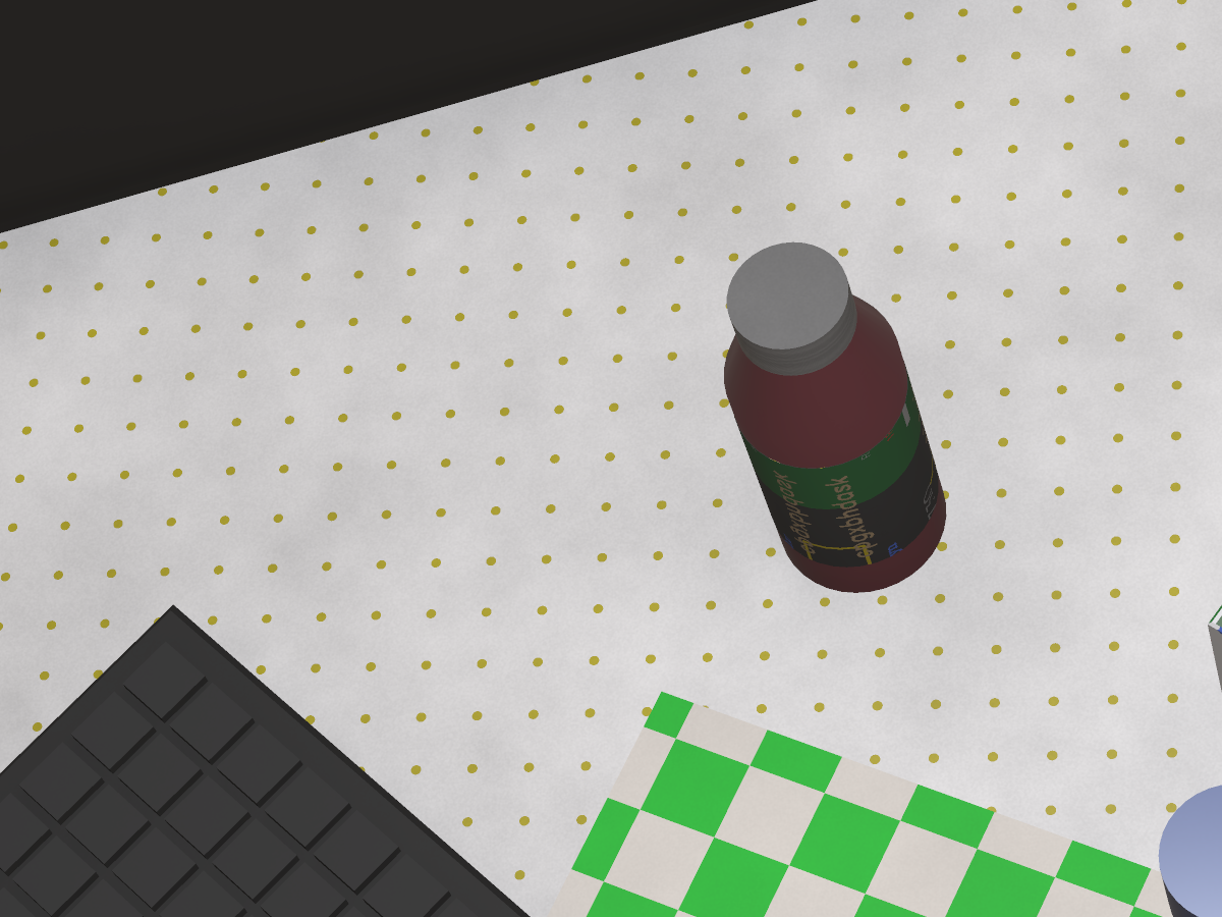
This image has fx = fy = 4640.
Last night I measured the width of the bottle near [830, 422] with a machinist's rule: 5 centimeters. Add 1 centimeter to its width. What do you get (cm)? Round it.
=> Going by the figure you gave, it's 6 centimeters.
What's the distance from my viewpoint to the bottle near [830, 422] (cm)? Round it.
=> The scene depth at the bottle near [830, 422] is 130 centimeters.
